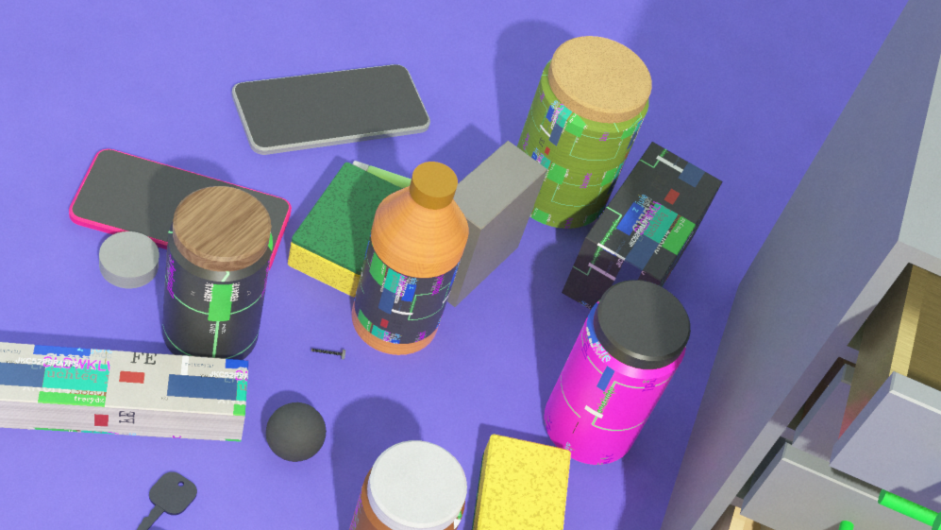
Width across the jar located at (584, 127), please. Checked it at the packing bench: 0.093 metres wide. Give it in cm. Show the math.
Actual size = 9.3 cm (given)
There's nothing to calculate: the width is 9.3 cm.
